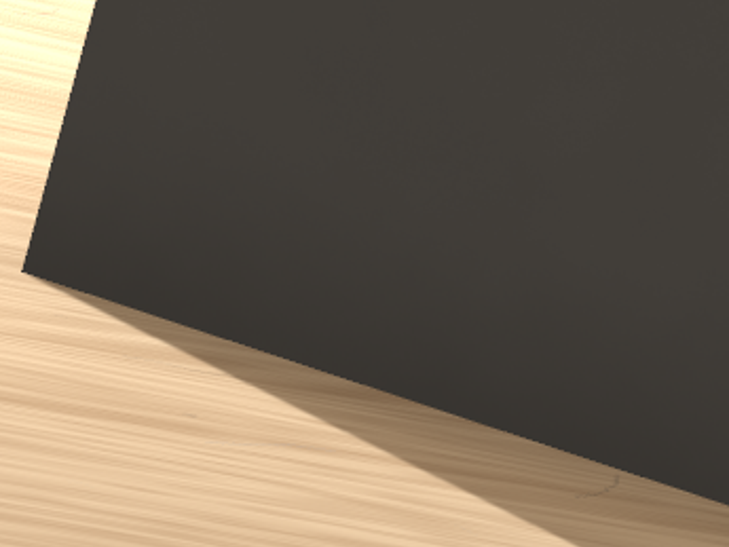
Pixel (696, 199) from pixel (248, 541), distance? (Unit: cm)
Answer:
About 15.1cm.
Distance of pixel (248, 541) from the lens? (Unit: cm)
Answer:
About 71.4cm.
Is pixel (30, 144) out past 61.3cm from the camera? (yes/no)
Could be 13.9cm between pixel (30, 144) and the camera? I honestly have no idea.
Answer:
Yes.
